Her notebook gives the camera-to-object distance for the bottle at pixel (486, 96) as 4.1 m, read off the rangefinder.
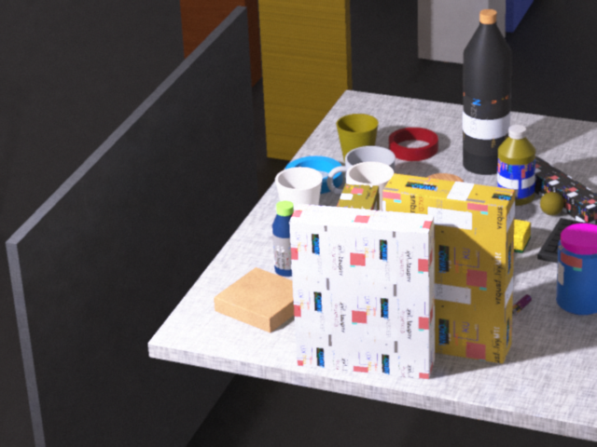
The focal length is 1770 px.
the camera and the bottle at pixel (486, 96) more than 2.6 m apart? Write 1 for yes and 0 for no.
1

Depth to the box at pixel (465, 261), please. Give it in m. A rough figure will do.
3.4

